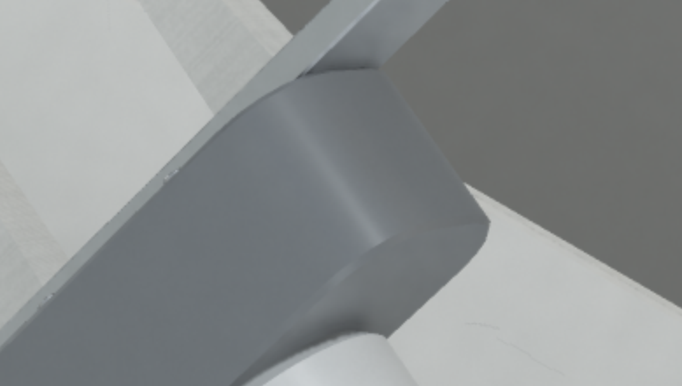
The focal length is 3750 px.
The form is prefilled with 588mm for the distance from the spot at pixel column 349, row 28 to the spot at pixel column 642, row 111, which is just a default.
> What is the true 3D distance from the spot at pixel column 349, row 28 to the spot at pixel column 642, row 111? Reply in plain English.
The direct distance between the spot at pixel column 349, row 28 and the spot at pixel column 642, row 111 works out to 1121mm.
